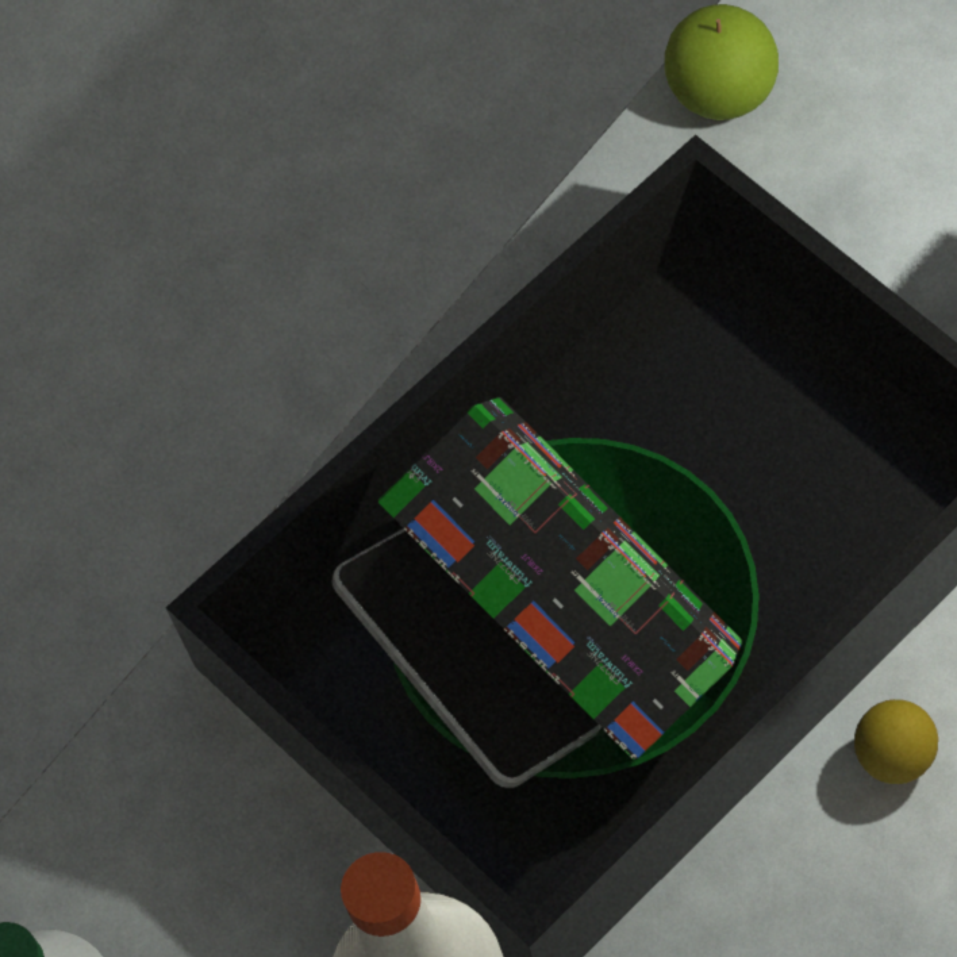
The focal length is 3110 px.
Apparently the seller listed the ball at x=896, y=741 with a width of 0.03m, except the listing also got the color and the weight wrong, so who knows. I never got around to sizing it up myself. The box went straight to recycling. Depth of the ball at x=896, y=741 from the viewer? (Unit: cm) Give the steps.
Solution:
Real size ≈ 4.1 cm
Opposite edges: (854, 741), (937, 741)
Size in the image = 937 - 854 = 83 px
Distance from the camera = focal length · real size / size in the image = 3110 · 4.1 / 83 = 153.6 cm
